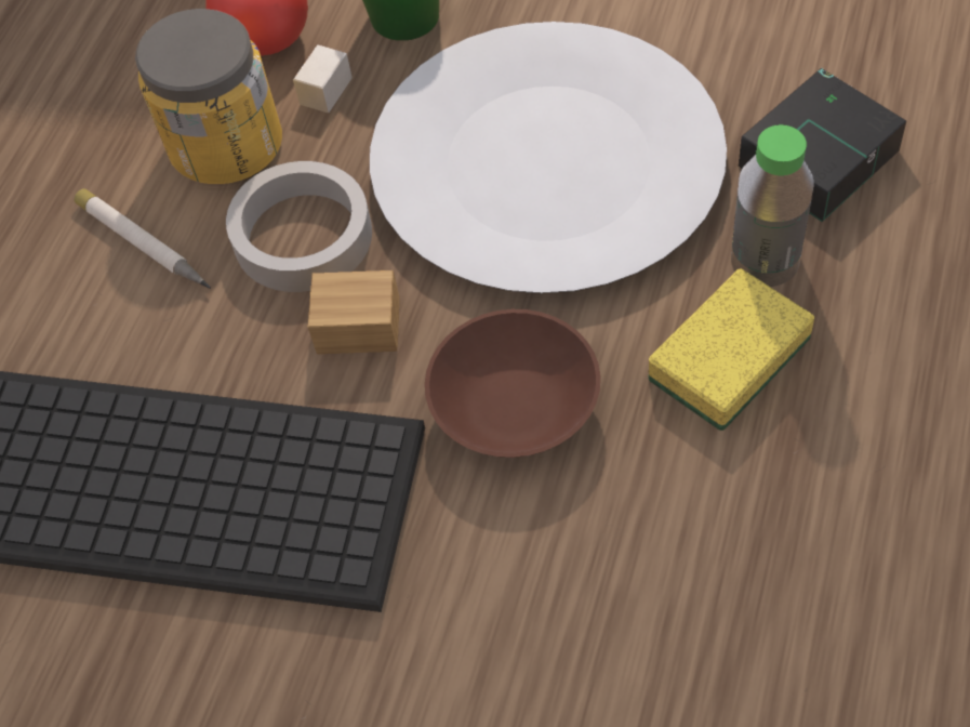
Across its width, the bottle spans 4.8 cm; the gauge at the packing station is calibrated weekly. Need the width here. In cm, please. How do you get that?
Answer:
Real size ≈ 4.8 cm (given)
There's nothing to calculate: the width is 4.8 cm.
